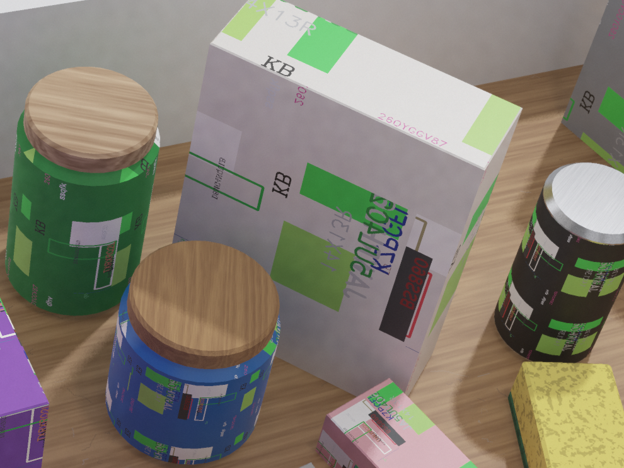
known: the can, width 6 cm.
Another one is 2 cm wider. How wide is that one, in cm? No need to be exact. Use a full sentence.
It works out to 8 cm.
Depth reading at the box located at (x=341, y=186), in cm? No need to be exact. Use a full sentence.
The camera sees the box located at (x=341, y=186) at a depth of 88 cm.
